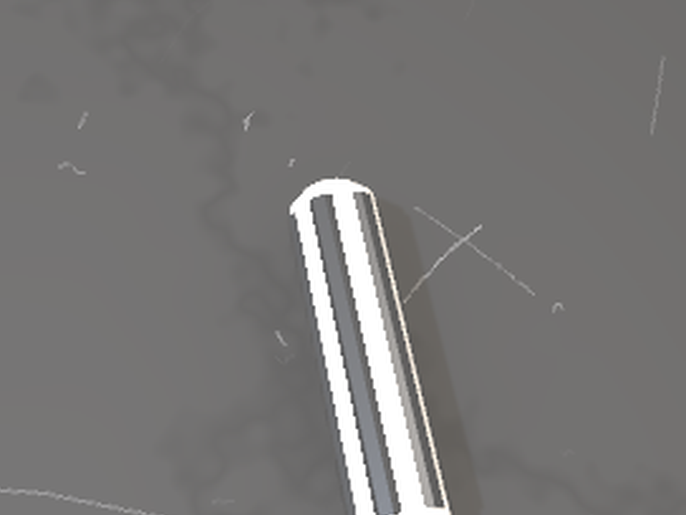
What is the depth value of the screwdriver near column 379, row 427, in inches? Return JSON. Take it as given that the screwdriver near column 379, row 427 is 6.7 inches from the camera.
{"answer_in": 6.7}
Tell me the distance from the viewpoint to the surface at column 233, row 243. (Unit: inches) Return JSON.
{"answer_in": 8}
